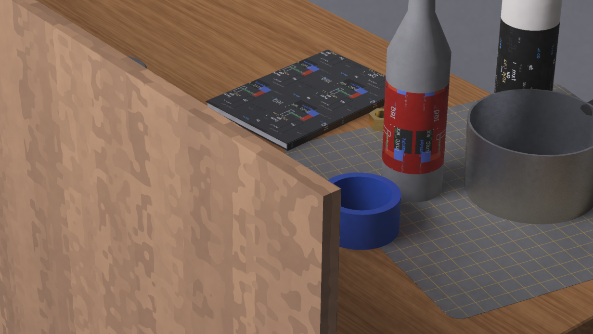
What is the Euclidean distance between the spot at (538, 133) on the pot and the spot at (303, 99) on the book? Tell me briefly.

Around 0.33 meters, point to point.

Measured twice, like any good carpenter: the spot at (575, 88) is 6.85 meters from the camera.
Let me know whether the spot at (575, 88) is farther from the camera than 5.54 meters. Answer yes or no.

yes

